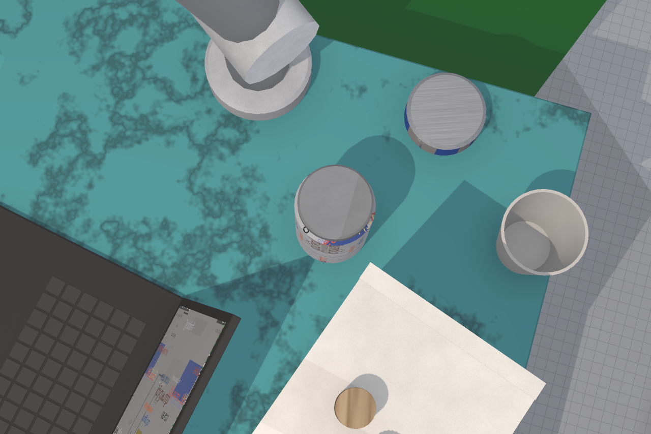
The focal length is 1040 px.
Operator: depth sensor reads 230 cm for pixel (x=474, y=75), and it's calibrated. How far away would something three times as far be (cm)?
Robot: 690 cm
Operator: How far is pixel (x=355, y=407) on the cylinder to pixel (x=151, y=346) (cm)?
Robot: 51.6 cm
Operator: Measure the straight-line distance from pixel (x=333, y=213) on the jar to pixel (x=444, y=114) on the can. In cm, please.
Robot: 28.4 cm
